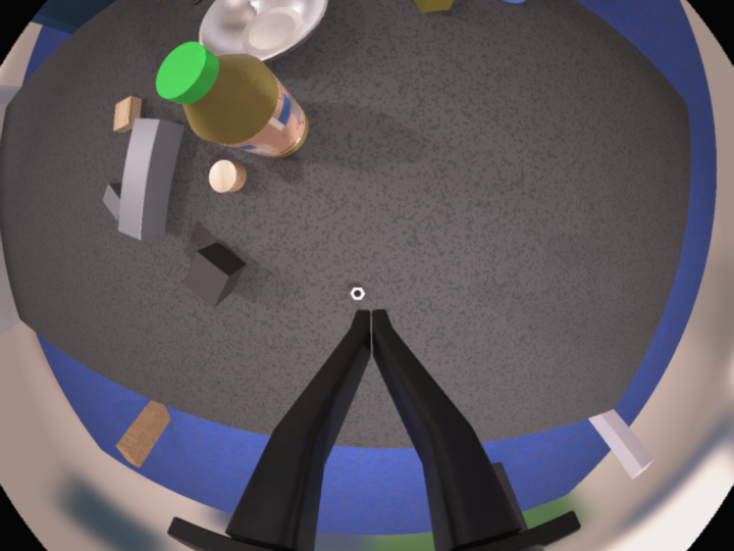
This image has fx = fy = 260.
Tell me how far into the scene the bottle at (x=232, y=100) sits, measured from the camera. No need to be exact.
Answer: Approximately 4 inches.
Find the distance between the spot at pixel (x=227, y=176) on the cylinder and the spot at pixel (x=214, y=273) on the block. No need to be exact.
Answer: About 4 inches, straight-line.
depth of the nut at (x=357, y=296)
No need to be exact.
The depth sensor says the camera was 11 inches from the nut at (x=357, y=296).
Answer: The depth is 11 inches.
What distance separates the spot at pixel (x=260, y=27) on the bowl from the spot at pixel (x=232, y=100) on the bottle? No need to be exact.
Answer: Straight line: 8 inches.
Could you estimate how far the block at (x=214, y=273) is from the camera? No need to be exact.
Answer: That's 9 inches.
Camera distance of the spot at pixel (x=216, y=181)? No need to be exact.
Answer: 9 inches.
